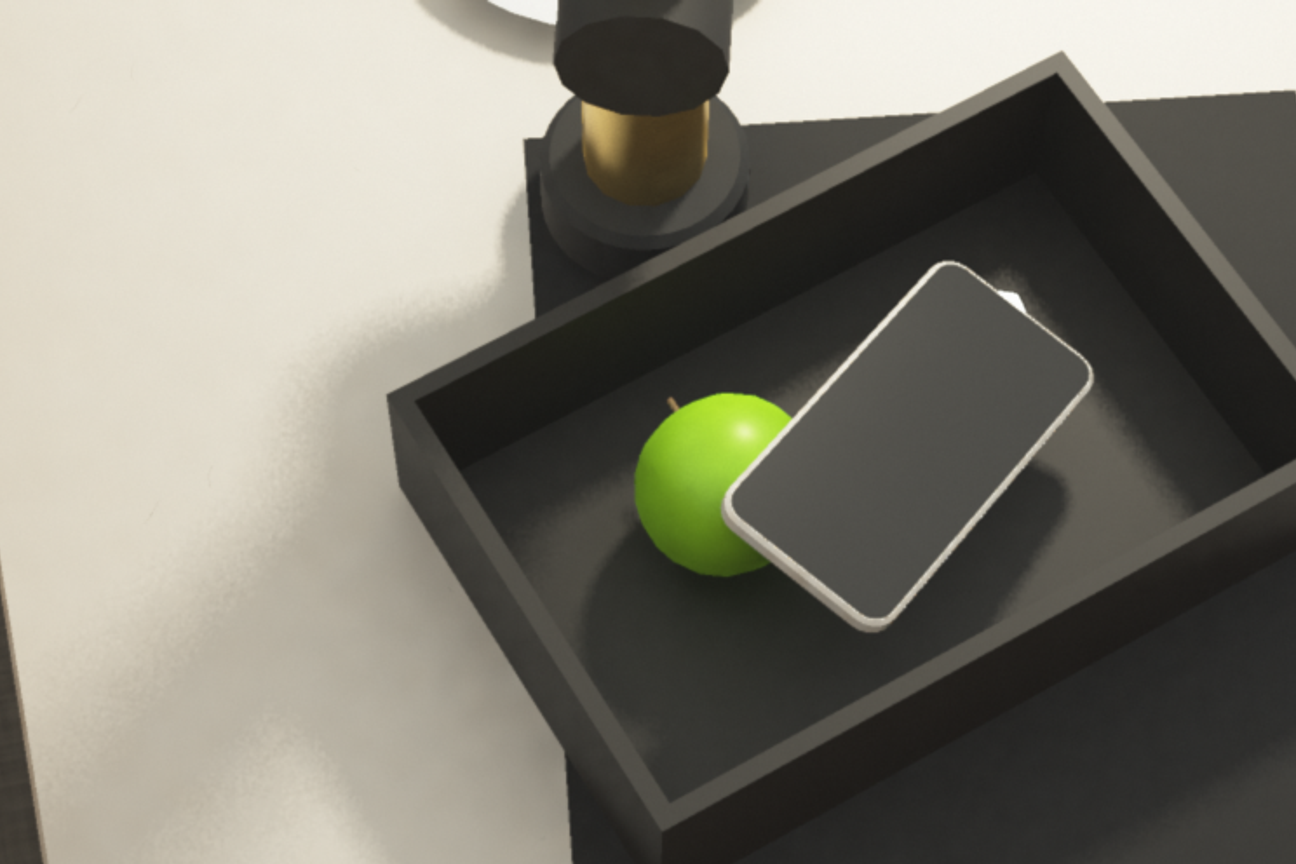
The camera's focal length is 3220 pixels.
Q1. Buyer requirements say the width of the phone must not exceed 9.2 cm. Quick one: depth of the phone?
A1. 119.2 cm.

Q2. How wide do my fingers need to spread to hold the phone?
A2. 7.6 cm.

